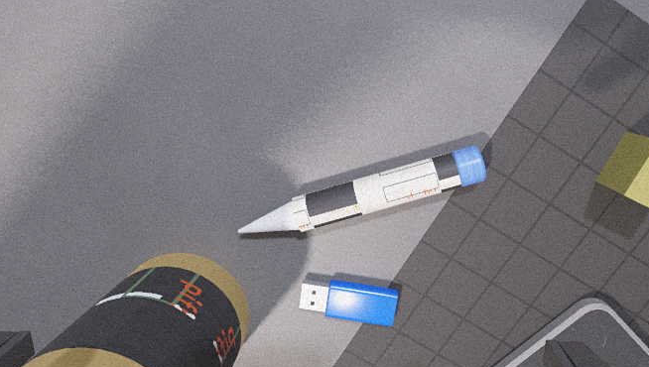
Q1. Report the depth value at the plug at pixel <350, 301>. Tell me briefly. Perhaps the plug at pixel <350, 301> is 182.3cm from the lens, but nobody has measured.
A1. Maybe 20.4cm.

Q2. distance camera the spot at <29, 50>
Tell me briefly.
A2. Depth: 19.9cm.

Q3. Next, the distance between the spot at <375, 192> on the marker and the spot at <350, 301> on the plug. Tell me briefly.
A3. Straight line: 5.2cm.

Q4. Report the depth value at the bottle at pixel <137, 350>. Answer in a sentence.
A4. I'd say 14.7cm.

